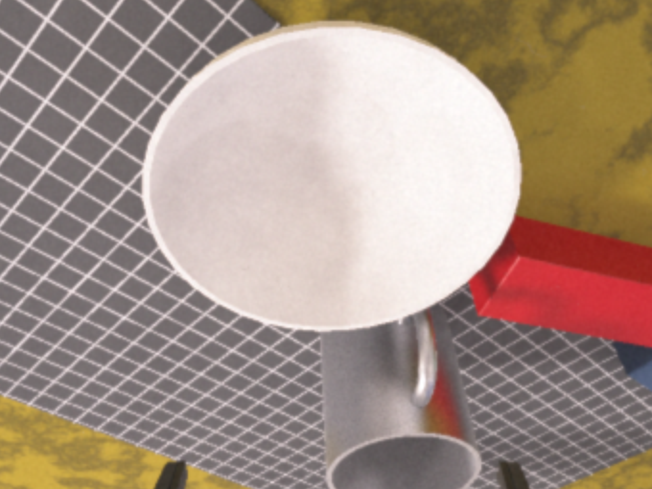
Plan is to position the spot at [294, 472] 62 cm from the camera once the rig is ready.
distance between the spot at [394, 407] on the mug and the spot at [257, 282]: 10.3 cm
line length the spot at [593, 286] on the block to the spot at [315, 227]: 16.6 cm
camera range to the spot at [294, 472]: 57.1 cm
